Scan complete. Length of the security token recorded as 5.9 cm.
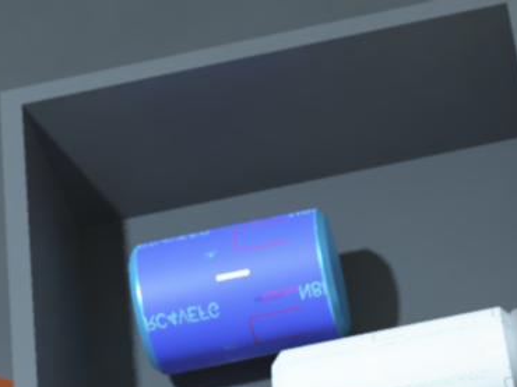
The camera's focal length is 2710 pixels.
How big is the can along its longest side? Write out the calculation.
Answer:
Distance from the camera ~ 149.2 cm
Edges: (135, 313), (342, 271)
Span in pixels = sqrt((342 - 135)**2 + (313 - 271)**2) = 211 px
Physical span = distance from the camera * span in pixels / focal length = 149.2 * 211 / 2710 = 11.6 cm
